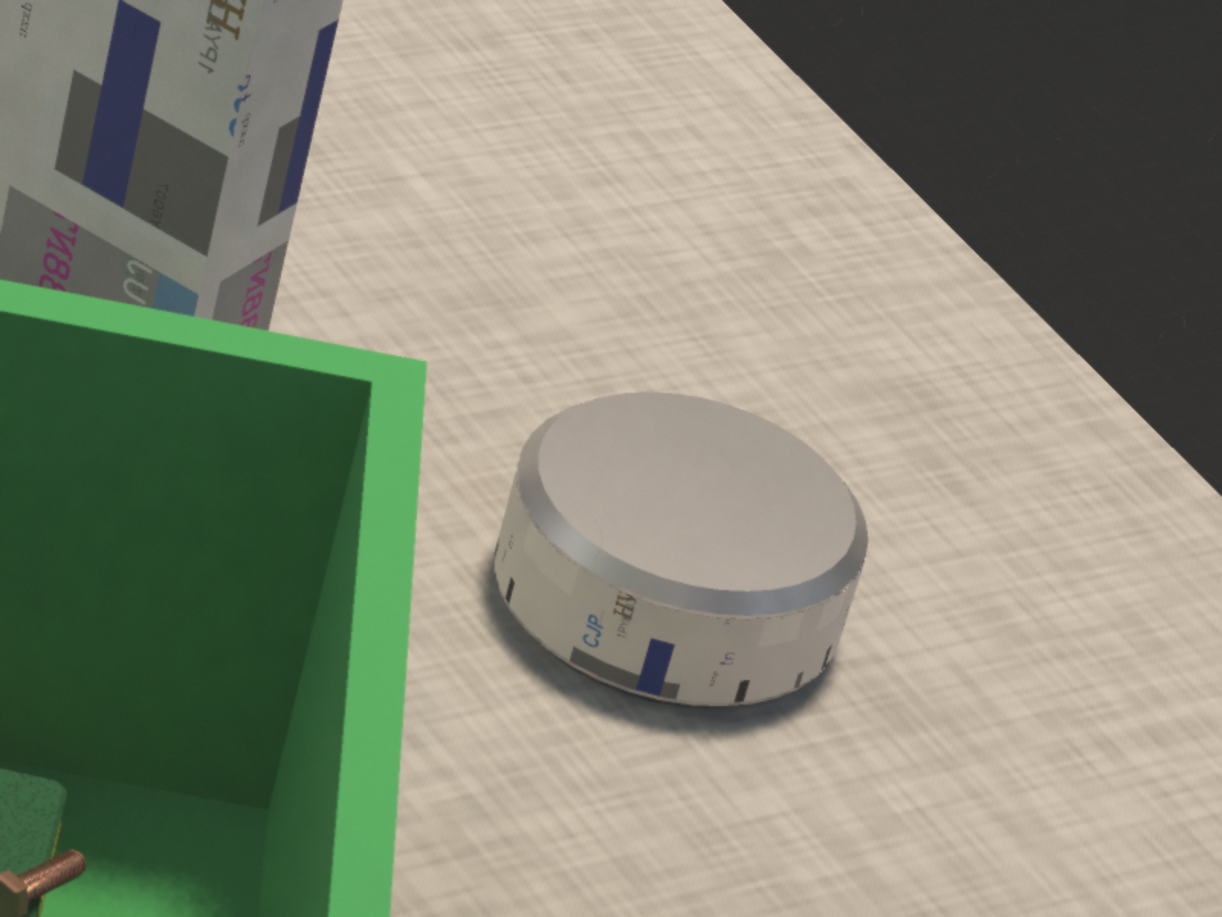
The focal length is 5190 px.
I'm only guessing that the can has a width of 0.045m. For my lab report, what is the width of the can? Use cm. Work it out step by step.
Distance ~ 121.6 cm
Edge pixels: (507, 503), (853, 597)
Size in pixels = sqrt((853 - 507)**2 + (597 - 503)**2) = 359 px
Physical size = distance * size in pixels / focal length = 121.6 * 359 / 5190 = 8.4 cm
